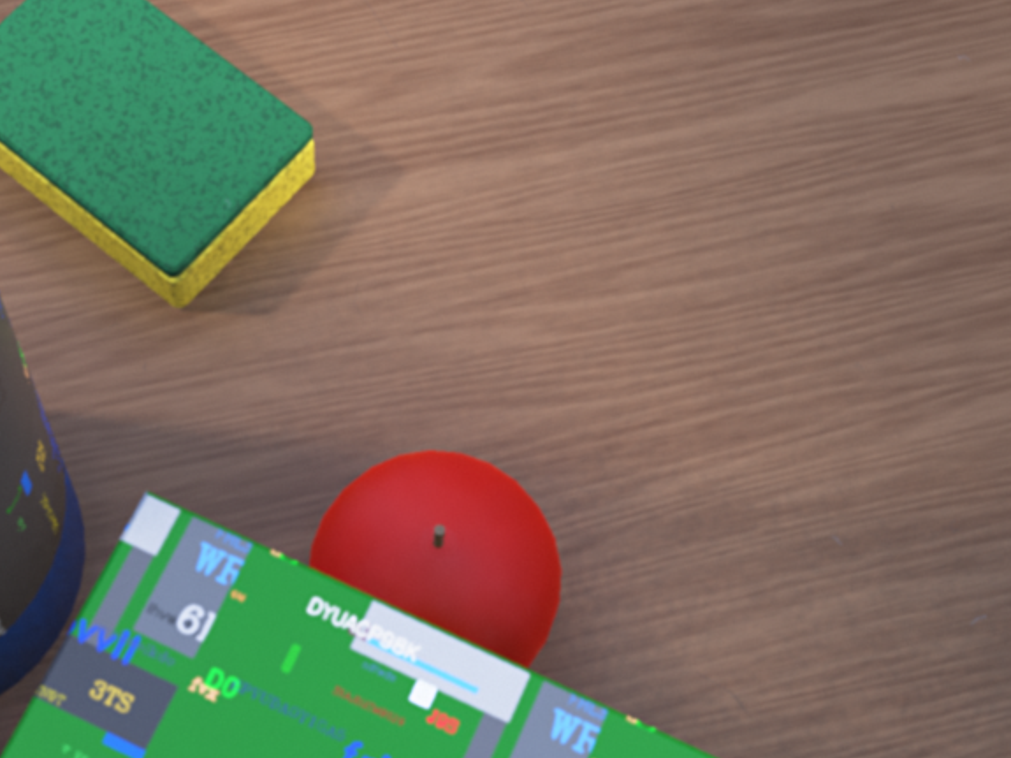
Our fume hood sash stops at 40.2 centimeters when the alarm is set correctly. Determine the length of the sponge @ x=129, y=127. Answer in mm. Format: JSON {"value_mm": 92}
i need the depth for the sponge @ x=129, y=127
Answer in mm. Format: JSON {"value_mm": 568}
